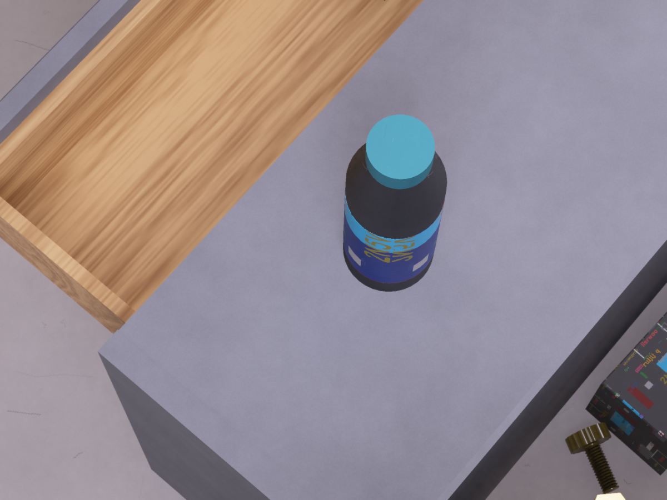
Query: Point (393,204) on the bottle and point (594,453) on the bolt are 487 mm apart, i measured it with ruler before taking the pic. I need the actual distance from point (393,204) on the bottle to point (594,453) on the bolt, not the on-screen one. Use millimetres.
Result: 487
